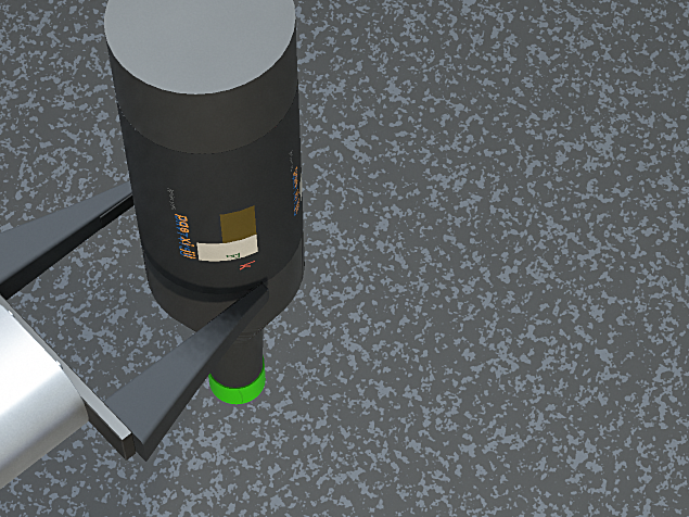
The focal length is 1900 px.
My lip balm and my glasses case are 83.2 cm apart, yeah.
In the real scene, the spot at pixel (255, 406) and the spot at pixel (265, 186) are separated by 106.8 cm, point to point.
